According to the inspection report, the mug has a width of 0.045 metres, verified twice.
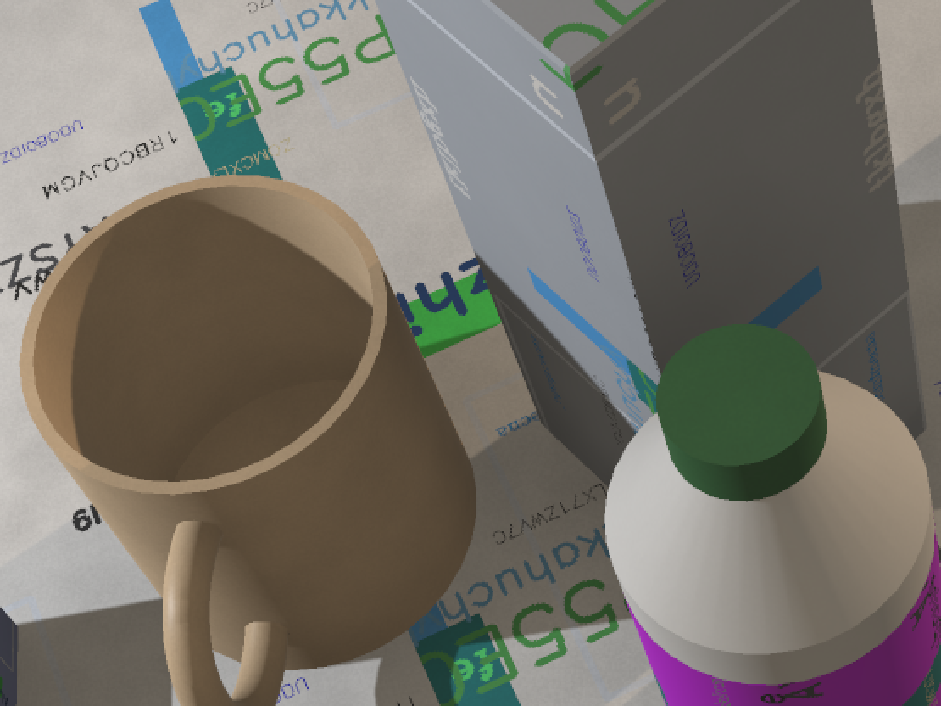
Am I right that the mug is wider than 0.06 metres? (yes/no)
no
